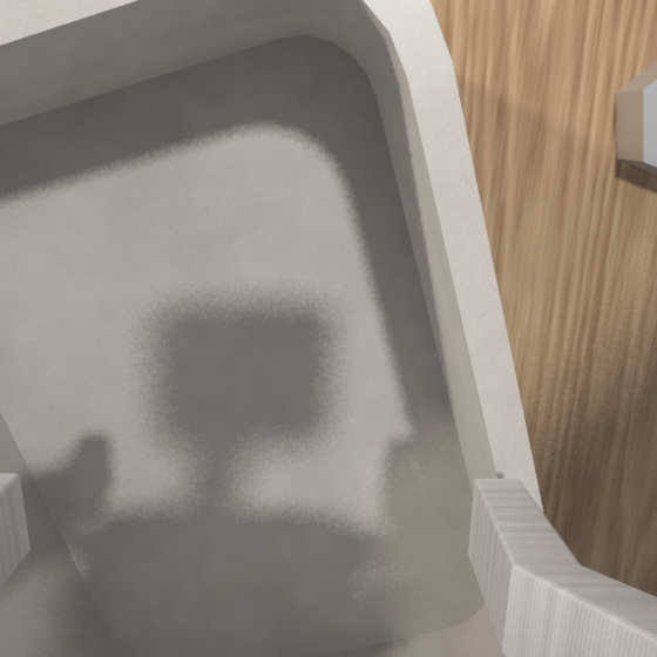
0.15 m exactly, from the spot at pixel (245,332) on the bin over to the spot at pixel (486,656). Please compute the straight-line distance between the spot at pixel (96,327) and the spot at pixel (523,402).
Straight line: 0.15 m.
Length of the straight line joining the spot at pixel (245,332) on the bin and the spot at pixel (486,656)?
0.15 m
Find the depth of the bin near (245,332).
The depth is 0.21 m.
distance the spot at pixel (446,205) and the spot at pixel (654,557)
0.2 m
